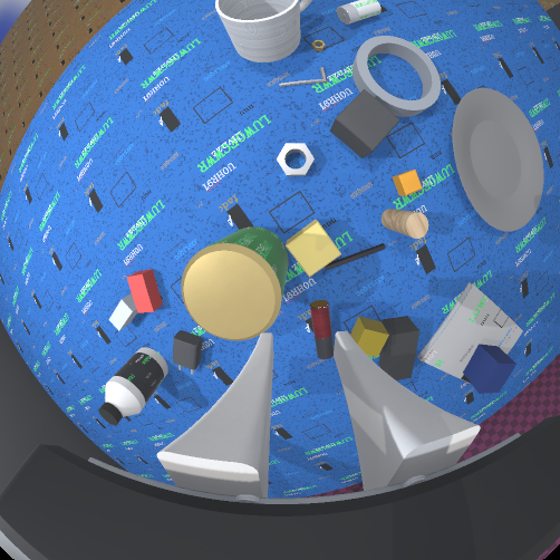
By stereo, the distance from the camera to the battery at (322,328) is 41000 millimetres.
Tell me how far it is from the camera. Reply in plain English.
41000 millimetres can't be right. It looks like about 266 millimetres.
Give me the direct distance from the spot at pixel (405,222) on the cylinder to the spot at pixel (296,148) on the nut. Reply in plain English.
That's roughly 123 millimetres.
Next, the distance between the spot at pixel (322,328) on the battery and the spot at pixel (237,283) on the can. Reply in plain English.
That's roughly 139 millimetres.
